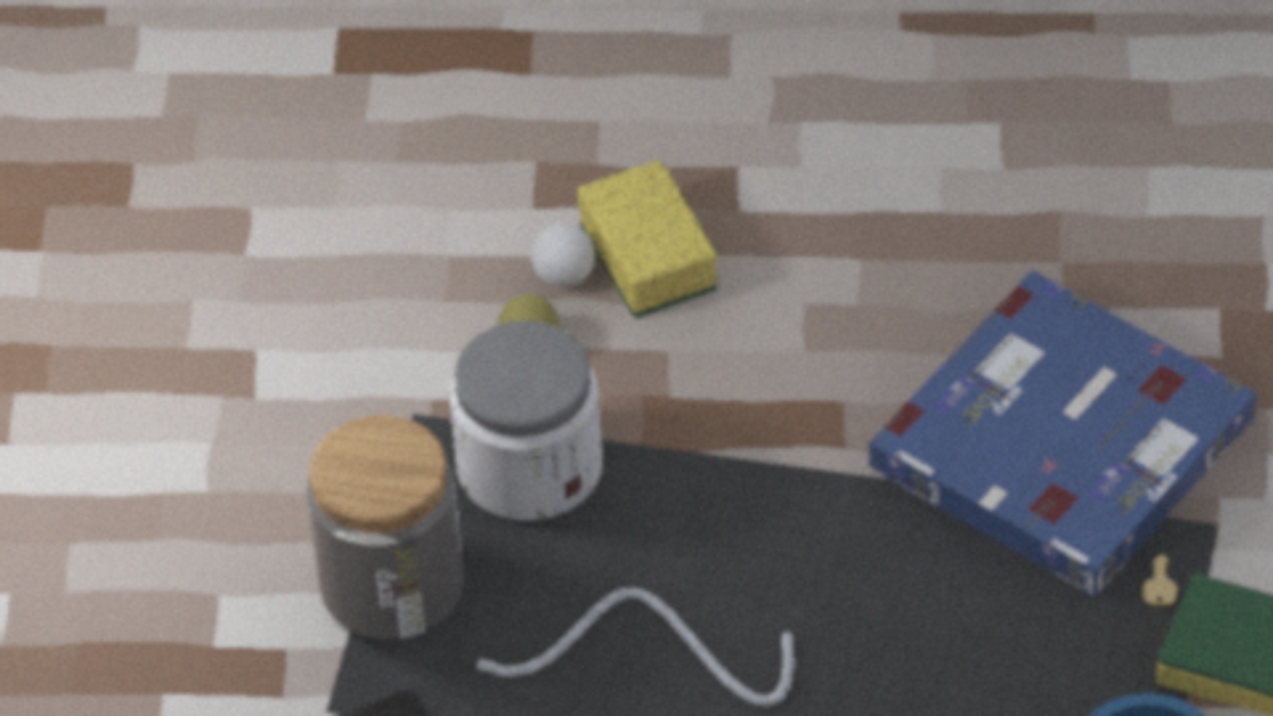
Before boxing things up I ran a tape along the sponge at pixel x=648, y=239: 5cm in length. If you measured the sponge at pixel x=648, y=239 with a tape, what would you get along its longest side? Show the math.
True span ≈ 5.0 cm, as given
So the length is 5.0 cm.
